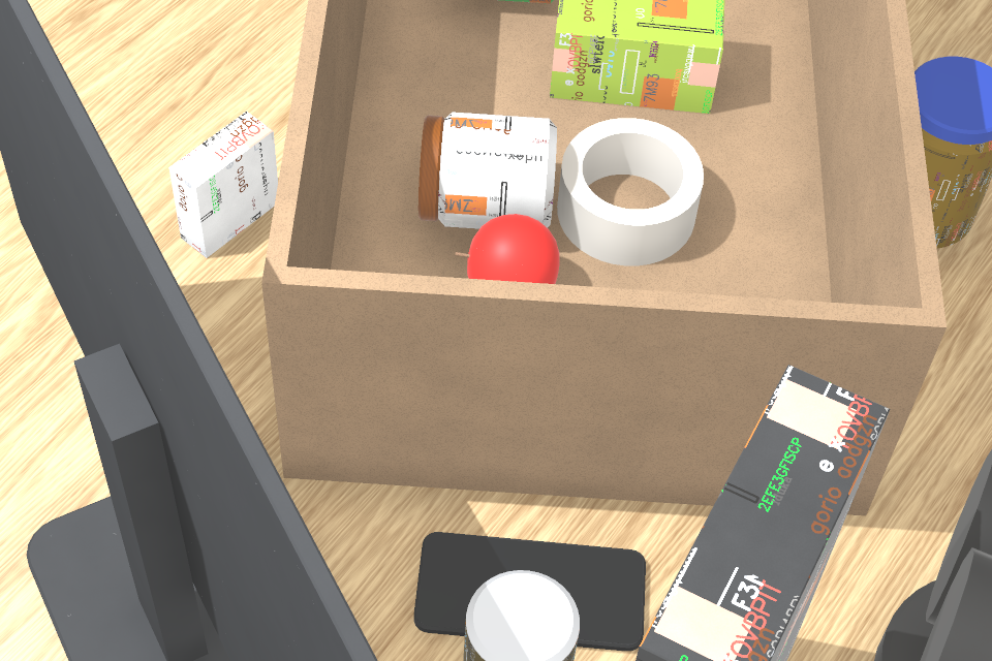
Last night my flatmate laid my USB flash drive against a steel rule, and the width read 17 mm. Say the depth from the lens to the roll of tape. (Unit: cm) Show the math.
True span ≈ 10.3 cm
Edge pixels: (560, 180), (697, 203)
Span in pixels = √((697 - 560)² + (203 - 180)²) = 139 px
Focal length ≈ 1730 px
Depth = focal length · true span / span in pixels = 1730 · 10.3 / 139 = 128.2 cm
